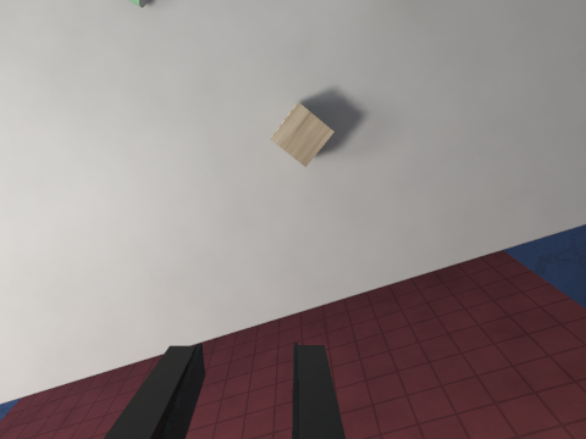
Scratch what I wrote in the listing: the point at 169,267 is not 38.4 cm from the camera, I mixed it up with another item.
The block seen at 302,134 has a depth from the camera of 31 cm.
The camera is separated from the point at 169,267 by 38.6 cm.
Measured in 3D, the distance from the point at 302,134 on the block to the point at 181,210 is 14.3 cm.
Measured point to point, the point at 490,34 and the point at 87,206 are 39.7 cm apart.
